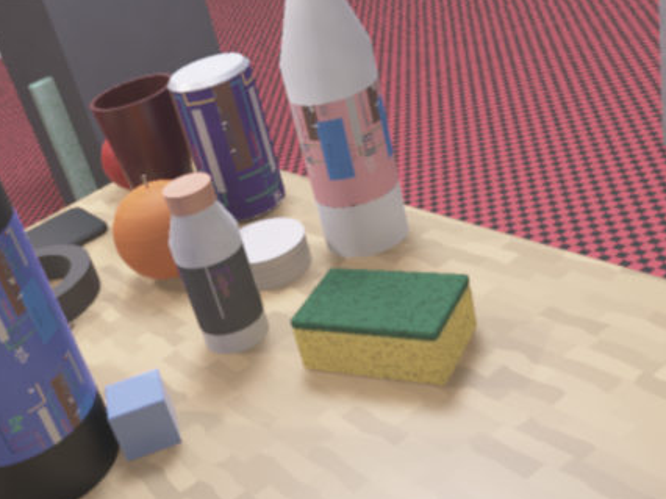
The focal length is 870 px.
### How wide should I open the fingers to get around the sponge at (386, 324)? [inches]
2.6in

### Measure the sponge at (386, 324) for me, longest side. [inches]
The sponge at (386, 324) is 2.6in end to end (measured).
2.6in

